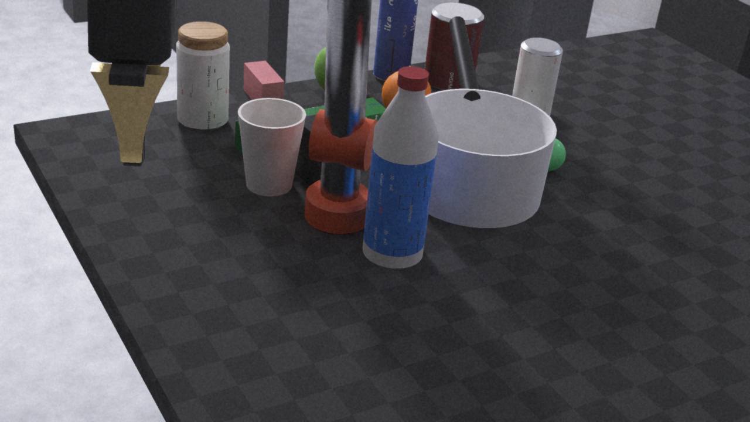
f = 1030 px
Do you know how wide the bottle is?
Looks like 6.4 centimetres.
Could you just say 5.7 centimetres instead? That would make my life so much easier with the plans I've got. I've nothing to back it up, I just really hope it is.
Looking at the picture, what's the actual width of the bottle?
Close to 6.4 centimetres.
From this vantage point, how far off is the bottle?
103.1 centimetres or so.
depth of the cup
That's 114.6 centimetres.
